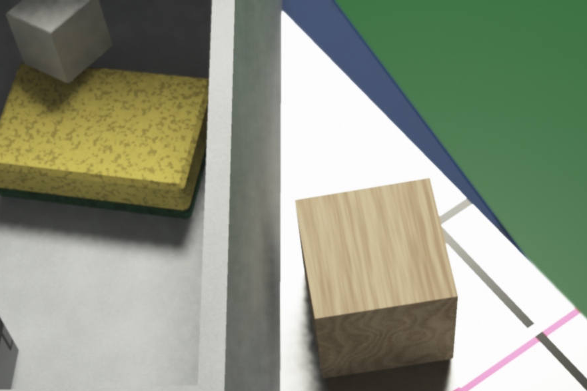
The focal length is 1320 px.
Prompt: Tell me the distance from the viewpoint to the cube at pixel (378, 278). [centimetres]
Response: 46.5 cm.

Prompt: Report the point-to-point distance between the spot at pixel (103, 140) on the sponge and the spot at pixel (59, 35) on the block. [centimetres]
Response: 4.6 cm.

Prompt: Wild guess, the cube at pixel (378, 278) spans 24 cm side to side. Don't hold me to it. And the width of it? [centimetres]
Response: 5.1 cm.

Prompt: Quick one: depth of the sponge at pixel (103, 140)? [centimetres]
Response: 54 cm.

